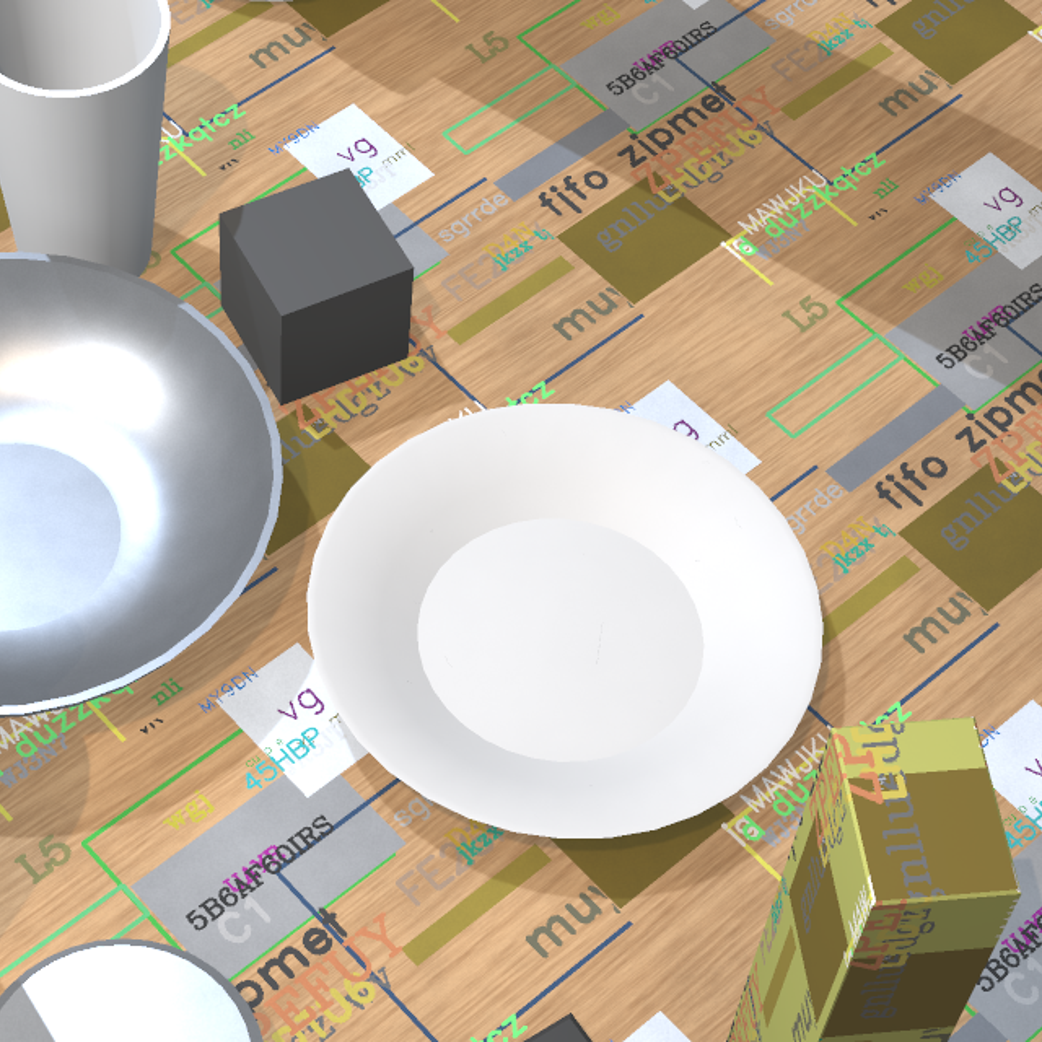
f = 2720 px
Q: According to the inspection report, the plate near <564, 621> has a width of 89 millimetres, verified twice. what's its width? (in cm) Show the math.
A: True span ~ 8.9 cm (given)
There's nothing to calculate: the width is 8.9 cm.
